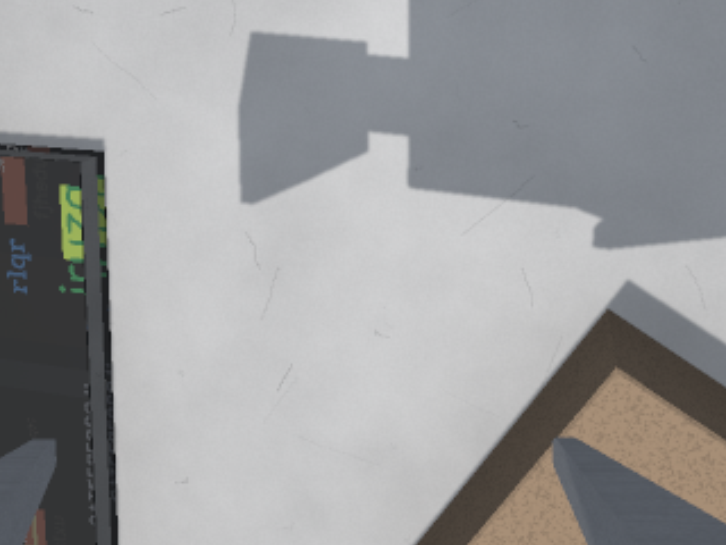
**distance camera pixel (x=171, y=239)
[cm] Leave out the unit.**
26.4

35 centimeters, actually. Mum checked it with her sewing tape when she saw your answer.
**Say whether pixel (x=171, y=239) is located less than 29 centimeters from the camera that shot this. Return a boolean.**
false

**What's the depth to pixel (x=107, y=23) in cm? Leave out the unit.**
32.7

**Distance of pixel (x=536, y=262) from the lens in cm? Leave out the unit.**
32.5

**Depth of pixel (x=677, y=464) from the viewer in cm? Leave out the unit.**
28.6

